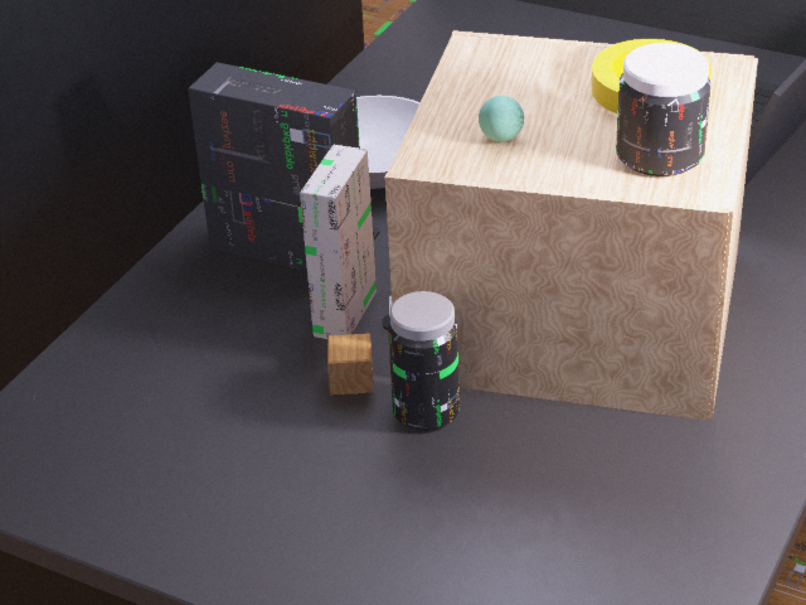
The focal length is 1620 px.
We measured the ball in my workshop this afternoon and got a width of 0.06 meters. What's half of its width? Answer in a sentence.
It works out to 0.03 meters.

